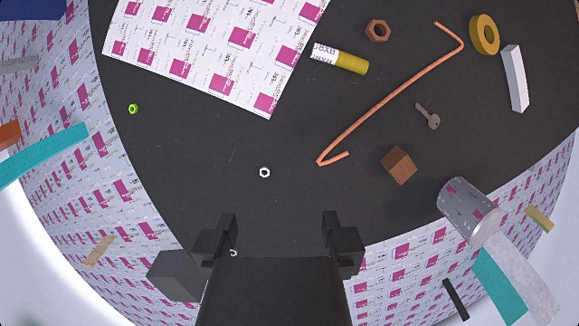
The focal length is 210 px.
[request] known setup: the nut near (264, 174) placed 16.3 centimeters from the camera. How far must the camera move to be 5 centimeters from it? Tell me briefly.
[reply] Going by the figure you gave, it's 11.3 centimeters.
